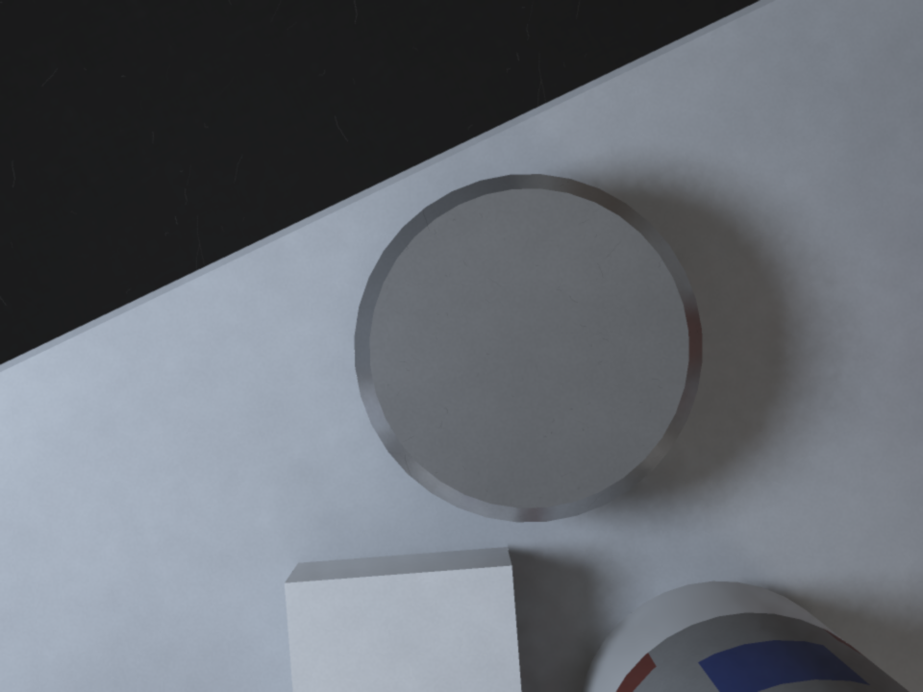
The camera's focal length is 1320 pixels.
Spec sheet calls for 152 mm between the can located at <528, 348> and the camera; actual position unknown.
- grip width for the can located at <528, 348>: 84 mm.
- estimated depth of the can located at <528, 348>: 318 mm.
